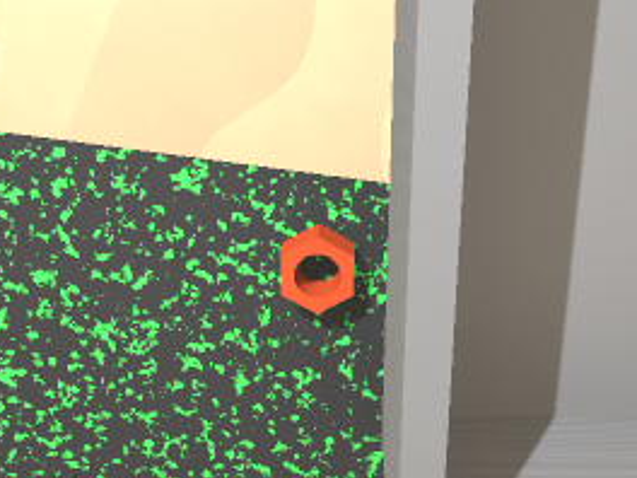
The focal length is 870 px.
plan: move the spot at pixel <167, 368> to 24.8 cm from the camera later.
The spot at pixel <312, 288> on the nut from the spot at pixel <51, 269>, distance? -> 6 cm
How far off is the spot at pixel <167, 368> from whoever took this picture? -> 21.1 cm
